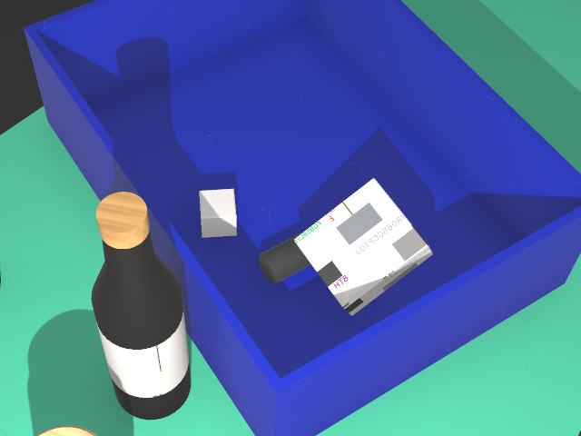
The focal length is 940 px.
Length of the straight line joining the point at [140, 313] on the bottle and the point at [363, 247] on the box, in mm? 212 mm
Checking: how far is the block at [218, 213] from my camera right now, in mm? 800 mm
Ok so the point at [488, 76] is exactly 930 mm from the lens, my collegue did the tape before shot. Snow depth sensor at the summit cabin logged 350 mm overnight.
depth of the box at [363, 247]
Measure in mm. 724 mm
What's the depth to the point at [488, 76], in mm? 930 mm
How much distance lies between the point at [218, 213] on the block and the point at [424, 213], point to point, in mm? 183 mm
